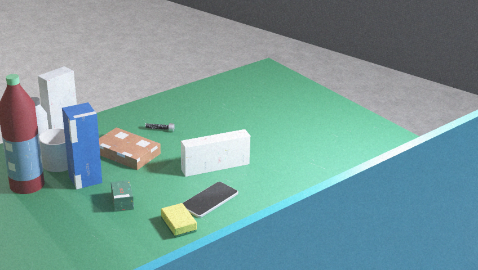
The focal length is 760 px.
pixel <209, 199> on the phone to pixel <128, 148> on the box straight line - 0.3 m
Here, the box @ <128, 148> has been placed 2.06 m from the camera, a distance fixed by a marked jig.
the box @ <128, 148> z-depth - 2.06 m
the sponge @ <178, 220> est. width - 0.06 m
